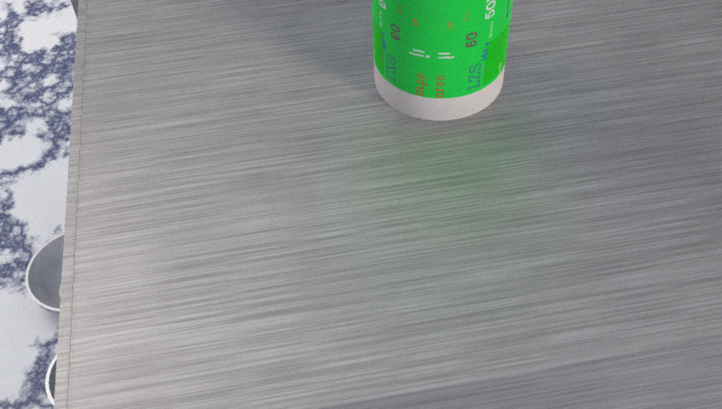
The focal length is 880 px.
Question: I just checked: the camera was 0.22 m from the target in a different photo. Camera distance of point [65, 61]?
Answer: approx. 1.246 m

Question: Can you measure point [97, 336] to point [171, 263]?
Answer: approx. 0.045 m

